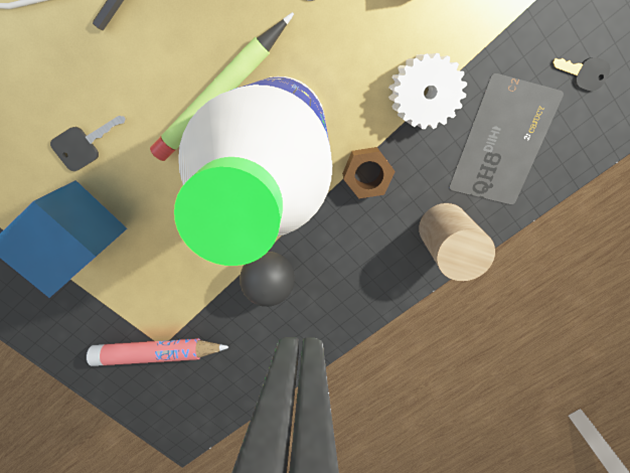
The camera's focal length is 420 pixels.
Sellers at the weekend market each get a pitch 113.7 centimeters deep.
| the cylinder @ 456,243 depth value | 27.7 centimeters |
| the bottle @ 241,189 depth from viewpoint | 11.4 centimeters |
